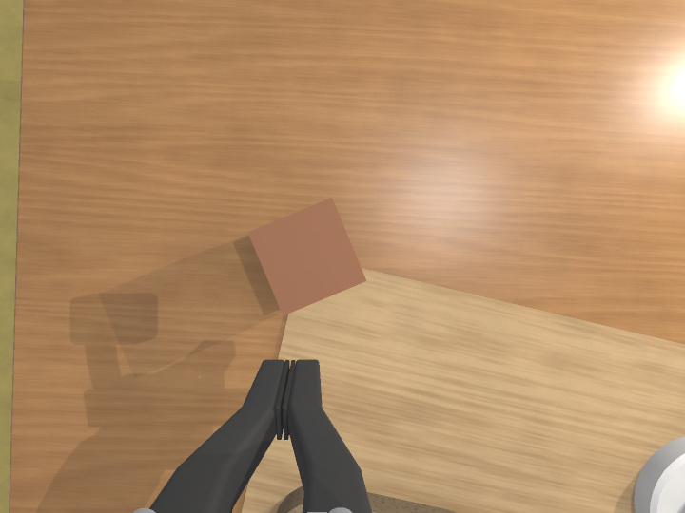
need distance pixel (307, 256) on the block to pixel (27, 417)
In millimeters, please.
229 mm

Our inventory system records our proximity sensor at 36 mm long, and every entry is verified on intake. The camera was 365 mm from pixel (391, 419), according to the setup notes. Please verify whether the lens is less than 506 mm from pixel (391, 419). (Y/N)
Y

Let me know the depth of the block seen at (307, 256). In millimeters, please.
304 mm

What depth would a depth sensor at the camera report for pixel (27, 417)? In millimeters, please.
359 mm

